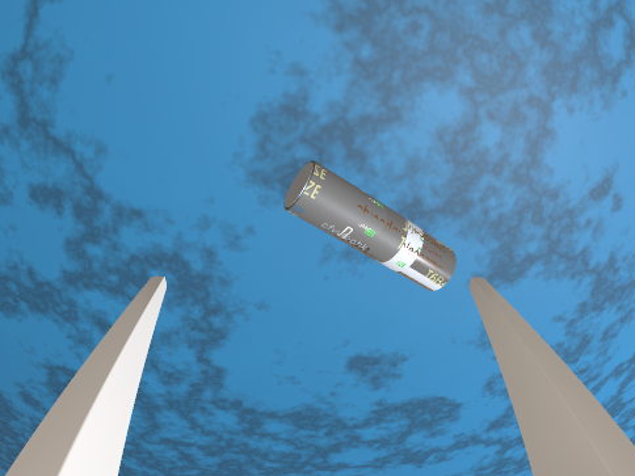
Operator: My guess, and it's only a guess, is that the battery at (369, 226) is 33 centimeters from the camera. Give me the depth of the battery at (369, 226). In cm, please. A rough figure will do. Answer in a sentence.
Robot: The camera is 12 centimeters from the battery at (369, 226).
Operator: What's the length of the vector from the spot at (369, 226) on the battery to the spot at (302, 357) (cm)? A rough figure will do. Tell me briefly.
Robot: About 9 centimeters.
